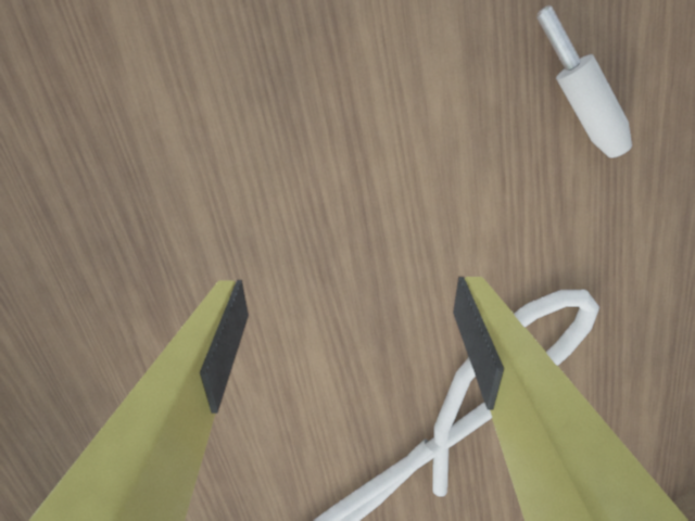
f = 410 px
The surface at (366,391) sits 0.15 m from the camera.
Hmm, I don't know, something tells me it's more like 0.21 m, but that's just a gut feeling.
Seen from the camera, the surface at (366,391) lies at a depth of 0.15 m.
